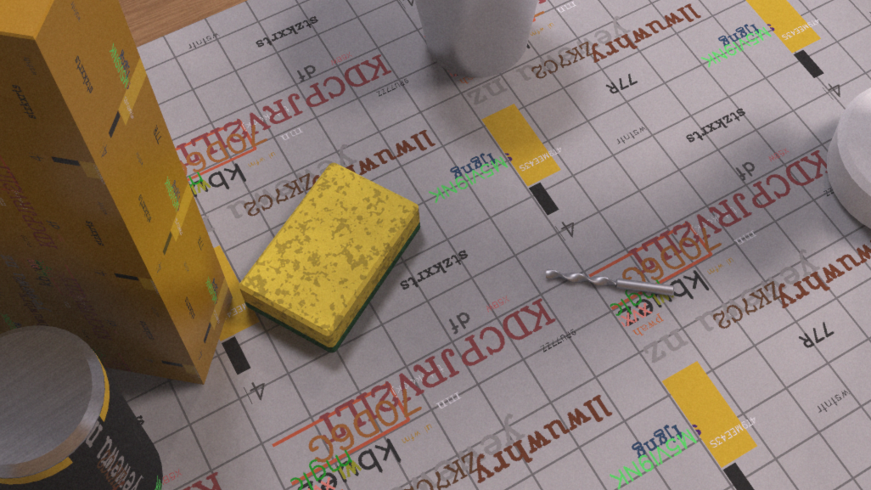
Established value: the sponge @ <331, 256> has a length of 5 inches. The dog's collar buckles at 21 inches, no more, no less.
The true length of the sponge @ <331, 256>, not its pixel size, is 5 inches.
